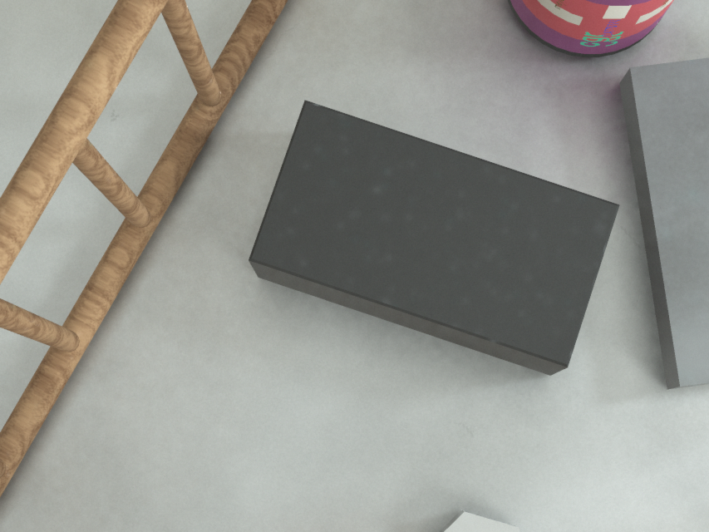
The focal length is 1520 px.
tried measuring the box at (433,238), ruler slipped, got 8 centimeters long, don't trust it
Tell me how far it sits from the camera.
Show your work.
Real span ≈ 10.6 cm
Opposite edges: (274, 186), (591, 292)
Span in the image = √((591 − 274)² + (292 − 186)²) = 334 px
Depth = focal length × real span / span in the image = 1520 × 10.6 / 334 = 48.2 cm
